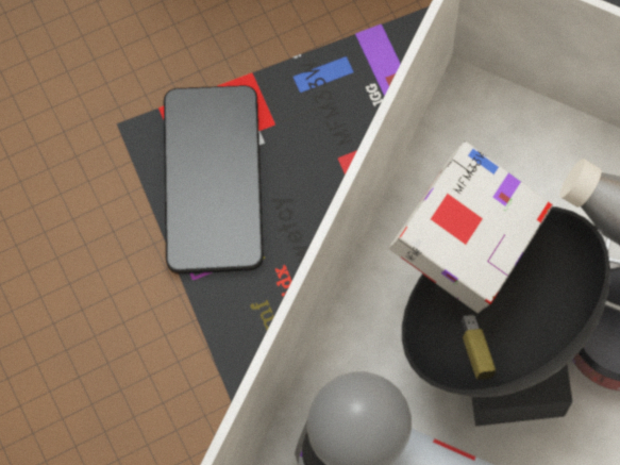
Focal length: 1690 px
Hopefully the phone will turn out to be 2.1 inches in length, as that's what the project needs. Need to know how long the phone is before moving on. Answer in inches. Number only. 5.7
